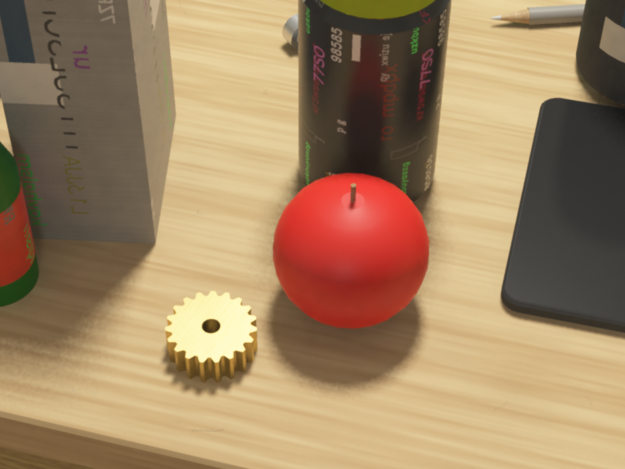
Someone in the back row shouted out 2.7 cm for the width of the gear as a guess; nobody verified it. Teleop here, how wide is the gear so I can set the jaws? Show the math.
Distance from the camera ≈ 69.3 cm
Edges: (166, 340), (256, 333)
Apparent size = sqrt((256 - 166)^2 + (340 - 333)^2) = 90 px
Focal length ≈ 1460 px
Real size = distance from the camera * apparent size / focal length = 69.3 * 90 / 1460 = 4.3 cm
